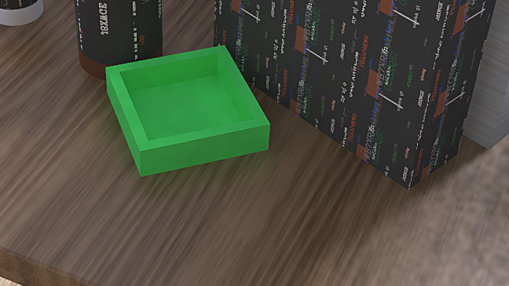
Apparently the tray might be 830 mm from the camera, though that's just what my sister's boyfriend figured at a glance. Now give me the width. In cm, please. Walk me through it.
Depth ~ 65.5 cm
Opposite edges: (119, 122), (252, 94)
Span in pixels = sqrt((252 - 119)**2 + (122 - 94)**2) = 136 px
Focal length ~ 970 px
Actual span = depth * span in pixels / focal length = 65.5 * 136 / 970 = 9.2 cm
